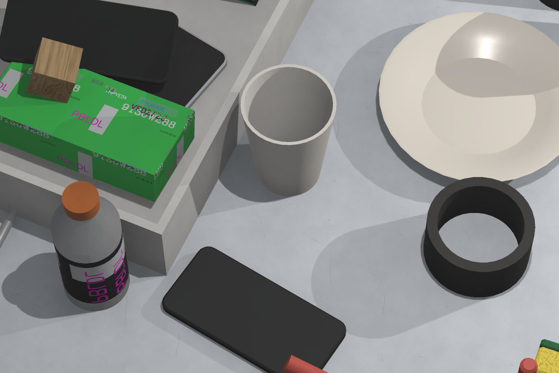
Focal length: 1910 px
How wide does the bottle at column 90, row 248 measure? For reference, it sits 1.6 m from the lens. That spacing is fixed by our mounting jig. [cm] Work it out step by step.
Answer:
Depth = 160.0 cm (your figure)
Endpoints: (56, 253), (123, 238)
Apparent span = √((123 − 56)² + (253 − 238)²) = 69 px
True span = depth × apparent span ÷ focal length = 160.0 × 69 ÷ 1910 = 5.8 cm
